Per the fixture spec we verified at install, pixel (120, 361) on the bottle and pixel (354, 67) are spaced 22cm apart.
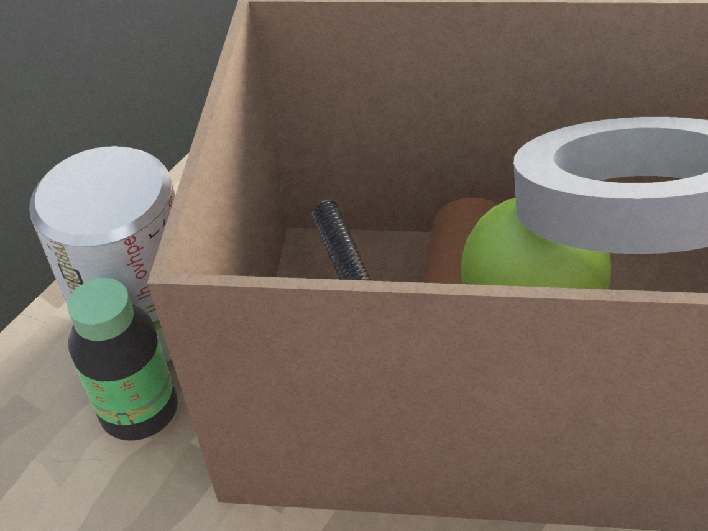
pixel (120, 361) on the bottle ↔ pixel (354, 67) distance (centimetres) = 22
